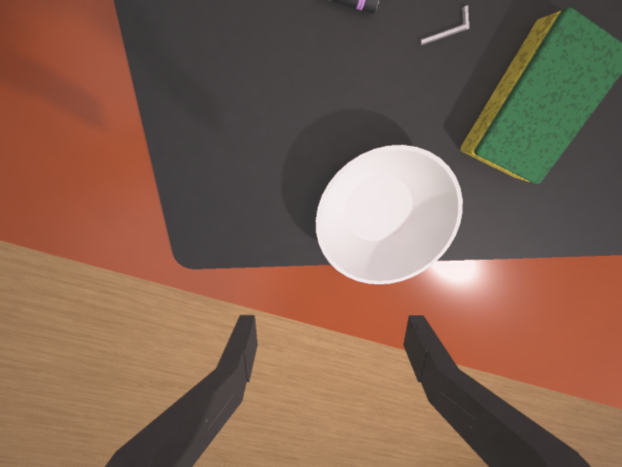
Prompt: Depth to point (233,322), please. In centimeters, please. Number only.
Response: 127

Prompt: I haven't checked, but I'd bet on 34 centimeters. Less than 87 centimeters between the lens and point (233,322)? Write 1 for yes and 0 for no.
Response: 0

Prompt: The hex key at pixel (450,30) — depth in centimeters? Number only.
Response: 18

